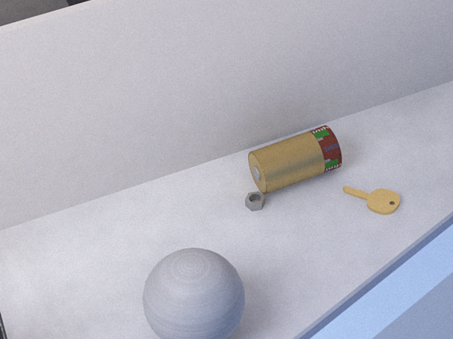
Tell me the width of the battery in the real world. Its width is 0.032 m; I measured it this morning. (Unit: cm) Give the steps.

True size = 3.2 cm (from the question)
No estimate is needed, so the answer is 3.2 cm.
